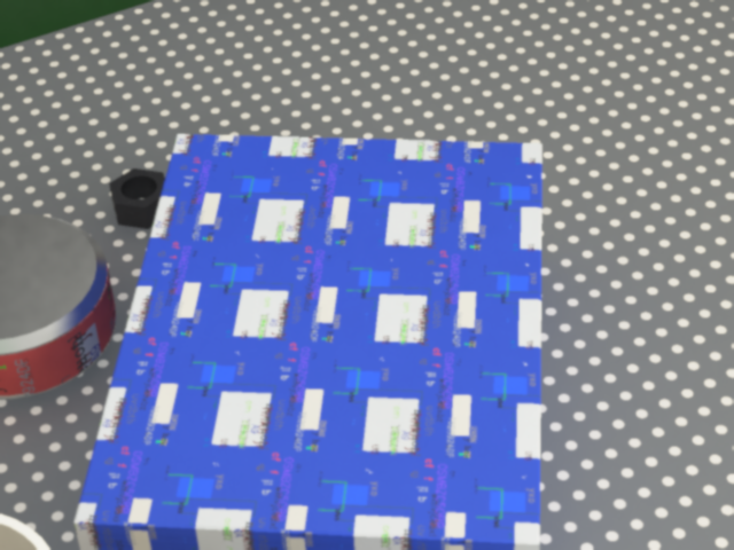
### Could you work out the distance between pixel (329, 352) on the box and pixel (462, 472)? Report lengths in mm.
75mm

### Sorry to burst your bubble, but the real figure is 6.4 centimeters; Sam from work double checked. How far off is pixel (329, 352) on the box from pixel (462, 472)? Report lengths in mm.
64mm

